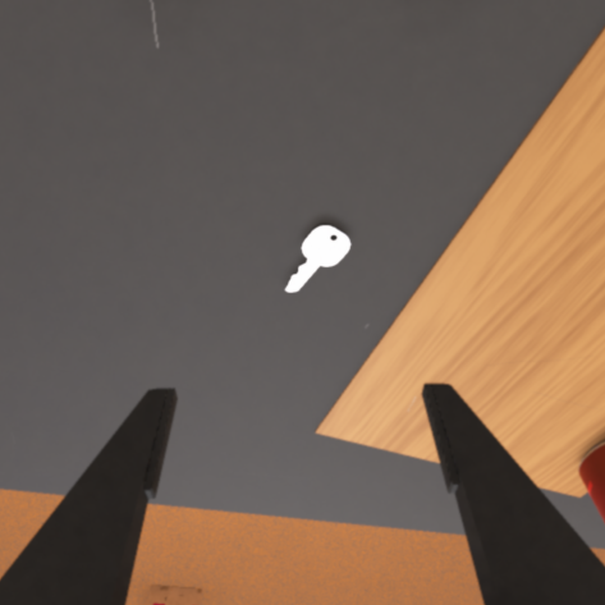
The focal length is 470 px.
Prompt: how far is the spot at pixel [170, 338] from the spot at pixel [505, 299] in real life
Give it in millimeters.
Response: Close to 176 millimetres.

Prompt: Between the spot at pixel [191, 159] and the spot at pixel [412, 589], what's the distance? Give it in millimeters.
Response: I get 2847 millimetres.

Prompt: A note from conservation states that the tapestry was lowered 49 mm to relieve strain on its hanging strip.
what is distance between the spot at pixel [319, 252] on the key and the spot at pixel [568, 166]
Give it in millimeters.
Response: Looks like 111 millimetres.

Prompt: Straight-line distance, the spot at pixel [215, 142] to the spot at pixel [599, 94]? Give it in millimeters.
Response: roughly 149 millimetres

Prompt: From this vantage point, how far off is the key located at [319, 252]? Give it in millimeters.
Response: 220 millimetres, roughly.

